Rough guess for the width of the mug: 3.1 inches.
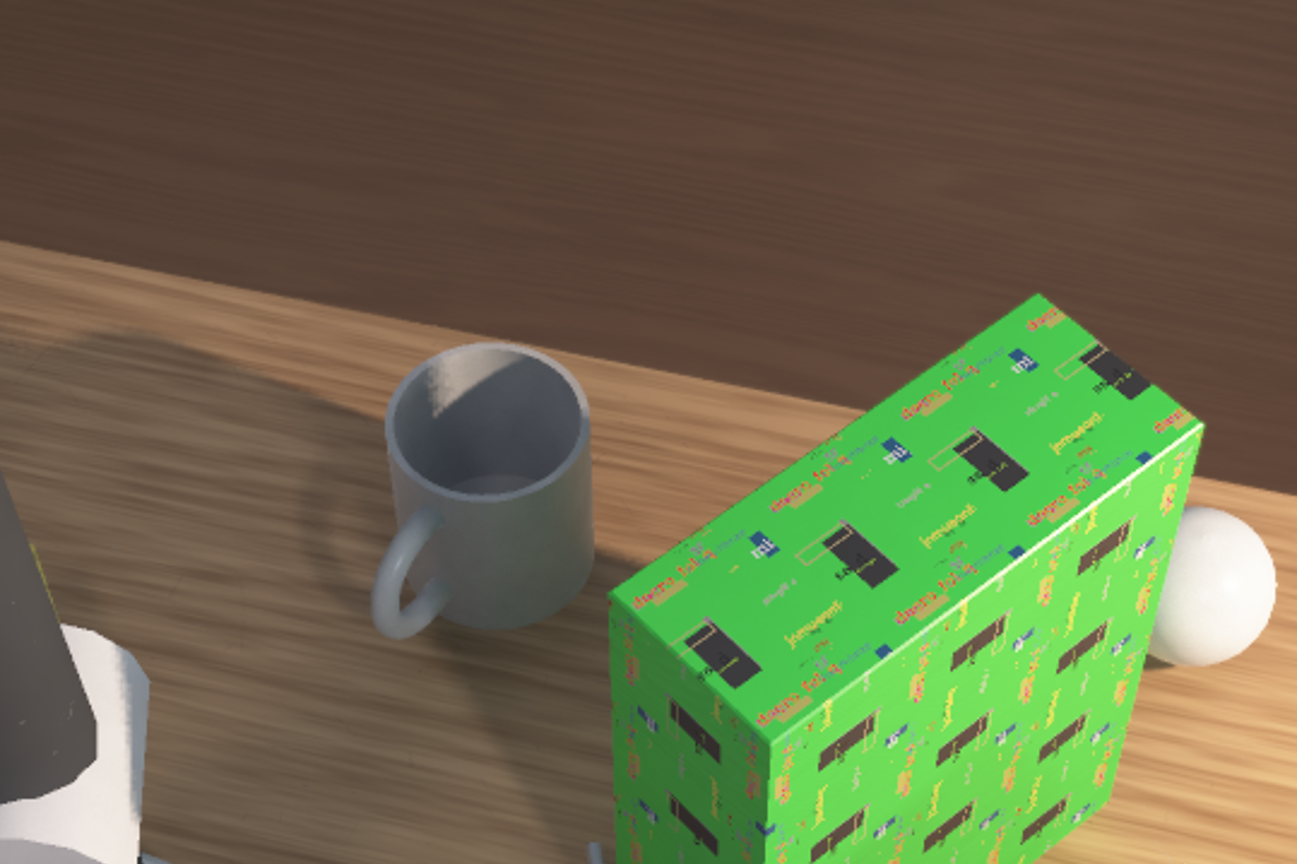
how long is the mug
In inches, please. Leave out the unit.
4
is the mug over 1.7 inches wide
Yes.
